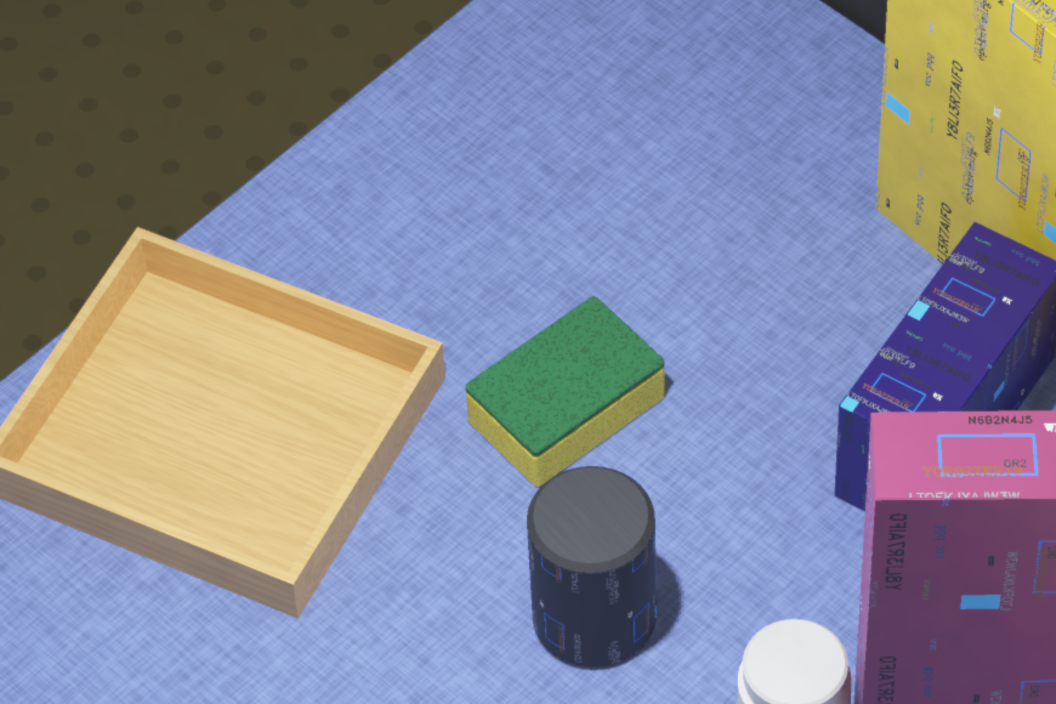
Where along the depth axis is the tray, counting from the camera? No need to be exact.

The camera sees the tray at a depth of 2.5m.

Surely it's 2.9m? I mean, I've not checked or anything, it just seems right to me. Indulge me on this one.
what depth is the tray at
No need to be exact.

The distance from the camera to the tray is 2.5m.

